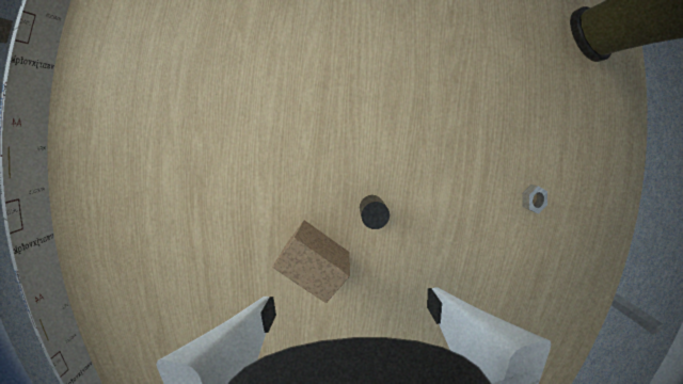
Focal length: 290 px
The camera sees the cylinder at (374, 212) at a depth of 28.7 centimeters.
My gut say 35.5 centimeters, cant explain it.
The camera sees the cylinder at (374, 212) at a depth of 28.7 centimeters.
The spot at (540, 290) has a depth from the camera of 34.5 centimeters.
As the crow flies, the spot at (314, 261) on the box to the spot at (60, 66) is 56.2 centimeters.
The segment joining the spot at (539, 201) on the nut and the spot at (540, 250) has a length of 7.7 centimeters.
